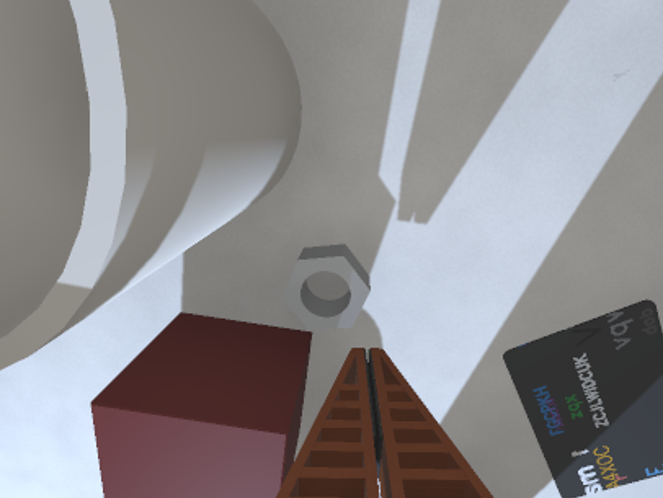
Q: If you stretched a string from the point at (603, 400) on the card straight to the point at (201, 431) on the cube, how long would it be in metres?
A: 0.148 m
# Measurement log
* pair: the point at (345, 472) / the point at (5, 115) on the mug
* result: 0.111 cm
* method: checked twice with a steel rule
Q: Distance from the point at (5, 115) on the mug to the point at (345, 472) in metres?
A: That 0.111 cm doesn't fit this picture. I'd estimate 0.111 m.
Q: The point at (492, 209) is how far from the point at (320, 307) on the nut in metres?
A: 0.066 m
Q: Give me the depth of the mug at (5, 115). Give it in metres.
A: 0.09 m
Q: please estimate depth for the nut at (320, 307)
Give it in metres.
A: 0.128 m
